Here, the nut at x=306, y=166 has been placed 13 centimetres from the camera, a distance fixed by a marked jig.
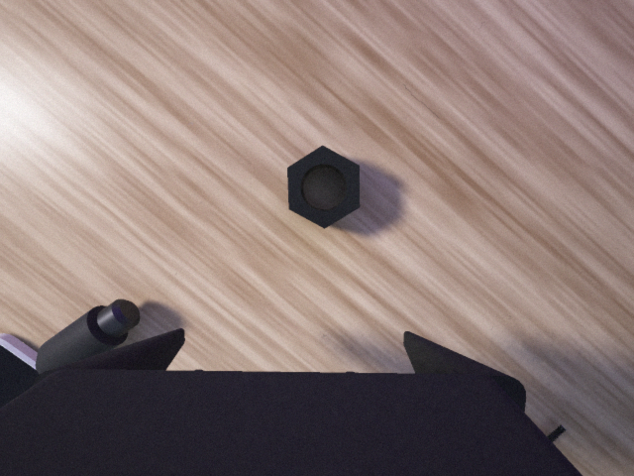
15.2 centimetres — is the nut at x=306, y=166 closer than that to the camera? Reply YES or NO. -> YES
